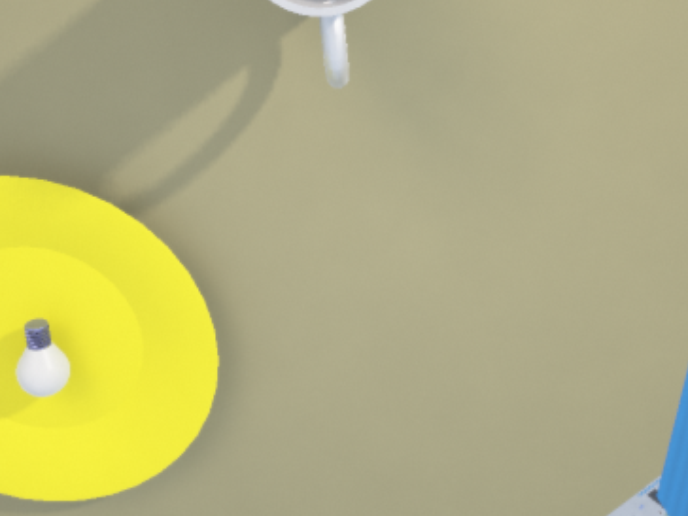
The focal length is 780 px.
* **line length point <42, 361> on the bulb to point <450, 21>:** 29 cm
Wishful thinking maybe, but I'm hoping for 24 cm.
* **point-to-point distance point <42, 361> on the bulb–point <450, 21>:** 29 cm
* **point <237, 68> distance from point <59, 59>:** 9 cm
